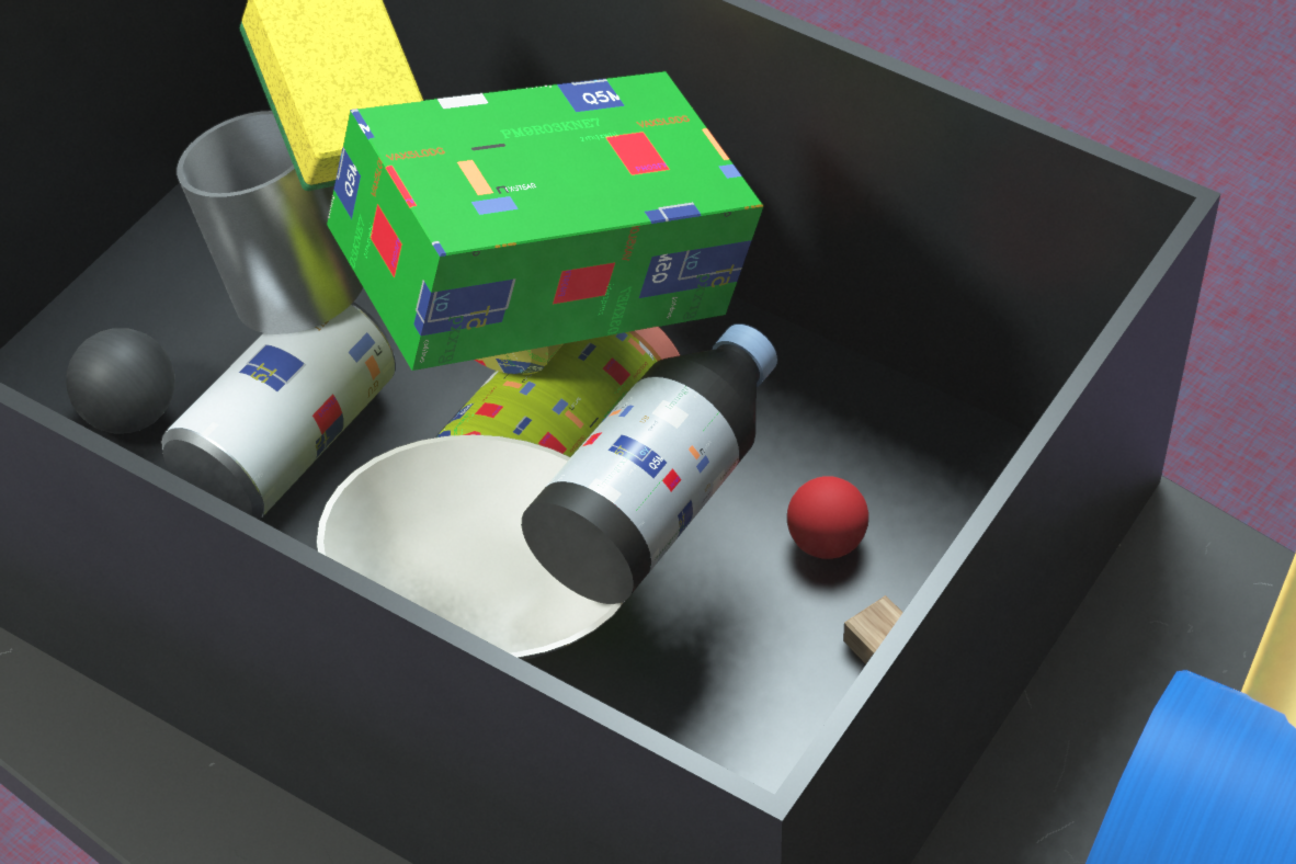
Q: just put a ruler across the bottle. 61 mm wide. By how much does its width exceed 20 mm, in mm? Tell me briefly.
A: That comes to 41 mm.
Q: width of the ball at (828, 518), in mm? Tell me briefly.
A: 42 mm wide.
